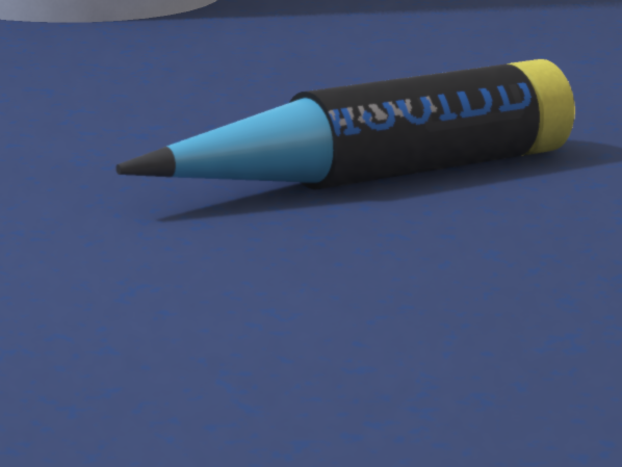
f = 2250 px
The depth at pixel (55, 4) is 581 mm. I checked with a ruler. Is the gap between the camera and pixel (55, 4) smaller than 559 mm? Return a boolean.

false

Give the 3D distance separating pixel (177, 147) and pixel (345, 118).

about 34 mm

